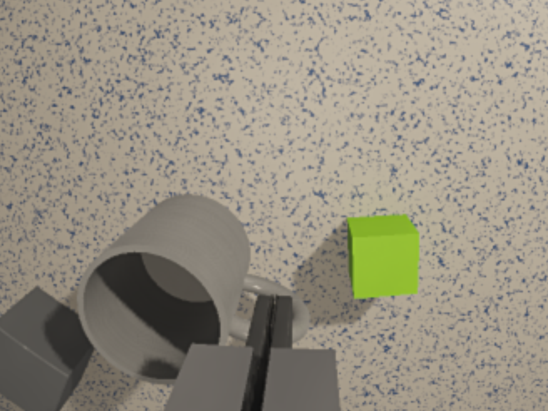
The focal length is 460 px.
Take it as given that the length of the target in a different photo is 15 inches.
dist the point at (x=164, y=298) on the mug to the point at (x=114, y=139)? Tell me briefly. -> It's about 3.8 inches.
